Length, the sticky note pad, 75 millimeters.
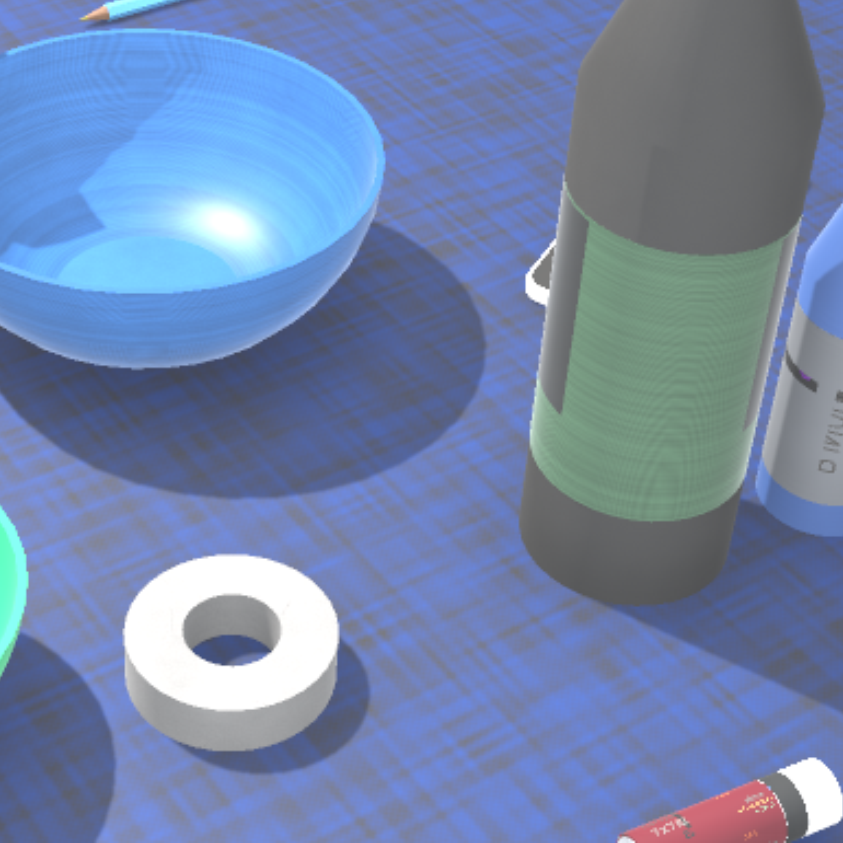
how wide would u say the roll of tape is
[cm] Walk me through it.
Distance ≈ 67.4 cm
Edge pixels: (125, 652), (336, 652)
Span in the image = 336 − 125 = 211 px
Focal length ≈ 2110 px
True span = distance × span in the image / focal length = 67.4 × 211 / 2110 = 6.7 cm
